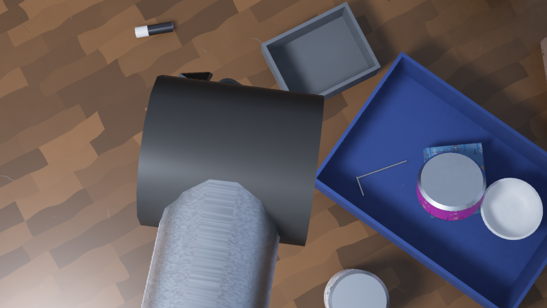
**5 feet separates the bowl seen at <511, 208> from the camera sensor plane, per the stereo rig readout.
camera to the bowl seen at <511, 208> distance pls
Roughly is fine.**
That's given as 5 feet.

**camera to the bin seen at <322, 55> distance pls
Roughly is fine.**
5 feet.

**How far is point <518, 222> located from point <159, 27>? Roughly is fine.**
Straight line: 2 feet.

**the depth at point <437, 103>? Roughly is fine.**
5 feet.

